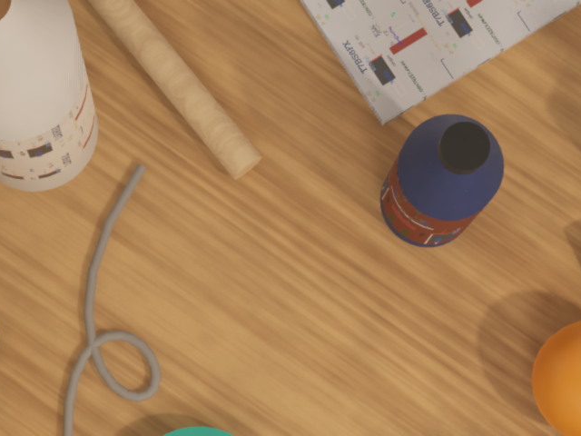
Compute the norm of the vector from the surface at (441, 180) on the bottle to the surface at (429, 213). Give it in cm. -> 3.5 cm
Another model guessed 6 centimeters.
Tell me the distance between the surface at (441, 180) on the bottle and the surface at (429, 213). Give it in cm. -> 3.5 cm
